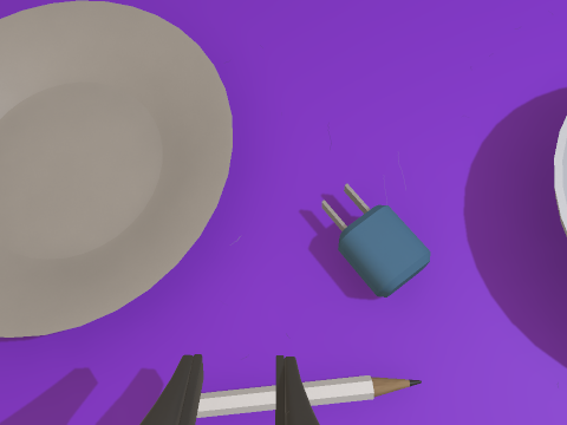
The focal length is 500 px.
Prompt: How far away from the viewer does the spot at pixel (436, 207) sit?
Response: In camera coordinates, the spot at pixel (436, 207) has a depth of 22.9cm.

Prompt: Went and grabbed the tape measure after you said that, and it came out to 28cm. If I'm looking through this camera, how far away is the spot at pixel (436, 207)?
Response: The depth of the spot at pixel (436, 207) is 28cm.

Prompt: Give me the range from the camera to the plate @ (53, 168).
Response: Relative to the camera, the plate @ (53, 168) sits at a depth of 29.5cm.

